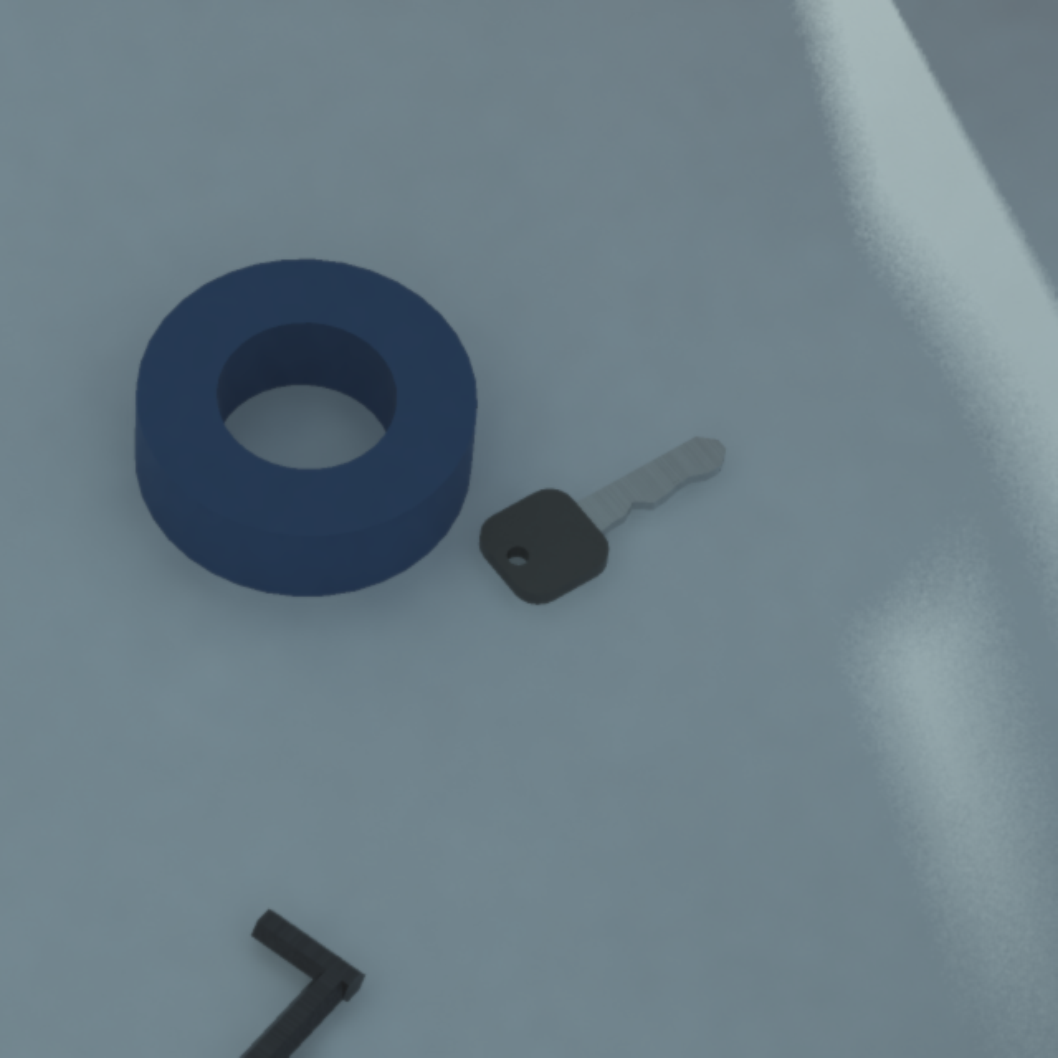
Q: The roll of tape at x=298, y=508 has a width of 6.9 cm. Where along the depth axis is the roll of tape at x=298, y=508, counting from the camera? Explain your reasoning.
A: True size = 6.9 cm, as given
Opposite edges: (137, 423), (474, 432)
Apparent size = √((474 - 137)² + (432 - 423)²) = 337 px
Focal length ≈ 6720 px
Distance = focal length × true size / apparent size = 6720 × 6.9 / 337 = 137.6 cm
